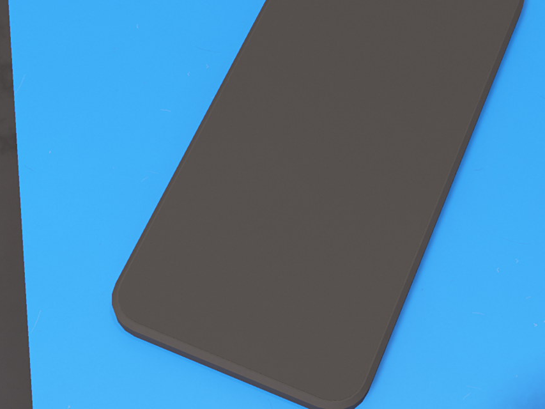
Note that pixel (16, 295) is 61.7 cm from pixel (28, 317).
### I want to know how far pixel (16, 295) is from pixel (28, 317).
61.7 cm

